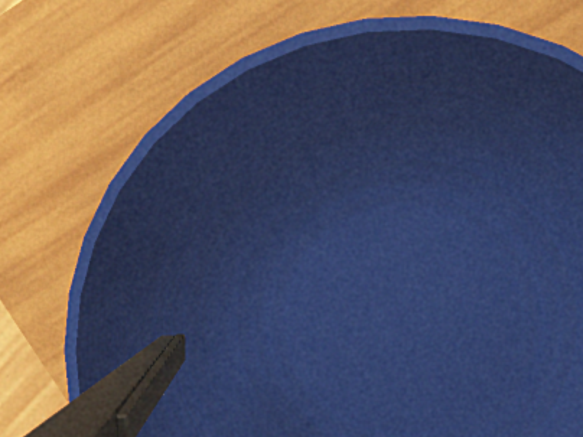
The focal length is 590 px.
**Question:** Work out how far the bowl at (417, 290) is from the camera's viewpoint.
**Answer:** 17.6 cm

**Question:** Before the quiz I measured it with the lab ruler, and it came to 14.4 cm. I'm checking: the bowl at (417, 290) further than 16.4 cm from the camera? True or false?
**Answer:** false

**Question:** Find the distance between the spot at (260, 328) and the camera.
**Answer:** 15.2 cm

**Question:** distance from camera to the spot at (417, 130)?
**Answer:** 13.1 cm

